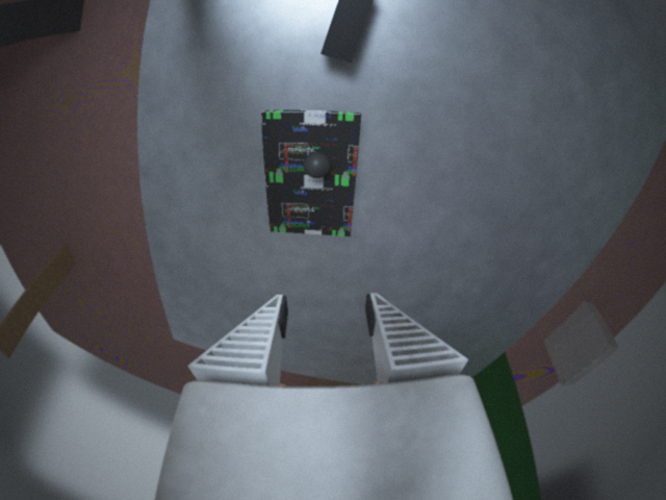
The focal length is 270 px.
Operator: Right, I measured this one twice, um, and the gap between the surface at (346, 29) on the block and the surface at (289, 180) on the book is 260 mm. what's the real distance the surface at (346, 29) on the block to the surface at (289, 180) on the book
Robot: It's 260 mm.
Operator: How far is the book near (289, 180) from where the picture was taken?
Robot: Depth: 452 mm.
